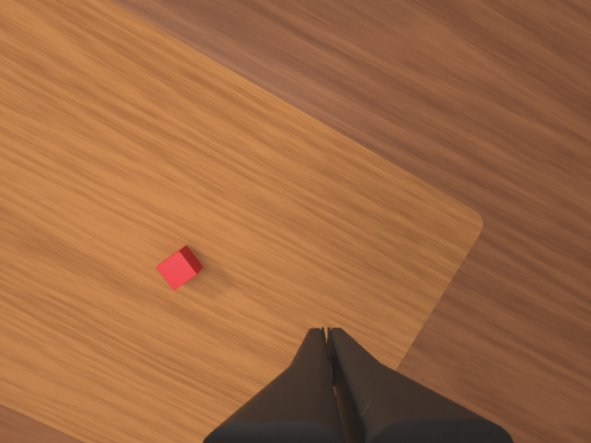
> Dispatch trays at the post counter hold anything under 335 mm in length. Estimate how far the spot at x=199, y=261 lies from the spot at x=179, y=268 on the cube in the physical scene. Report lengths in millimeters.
26 mm
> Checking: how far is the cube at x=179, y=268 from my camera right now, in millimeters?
305 mm
